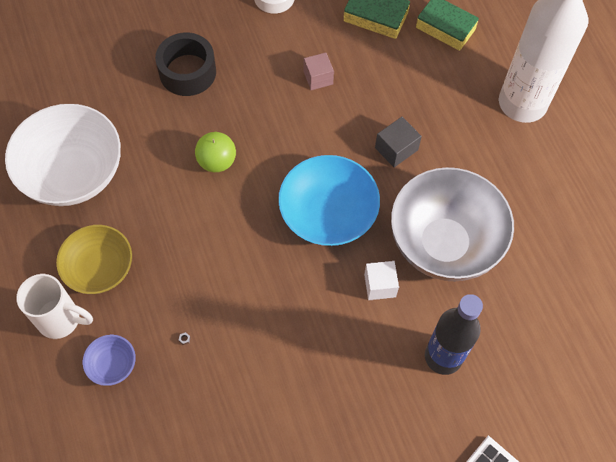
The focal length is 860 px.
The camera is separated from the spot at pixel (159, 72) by 1511 mm.
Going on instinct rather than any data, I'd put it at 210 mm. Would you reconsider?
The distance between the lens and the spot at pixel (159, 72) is 1511 mm.
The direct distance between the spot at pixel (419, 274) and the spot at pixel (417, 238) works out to 62 mm.
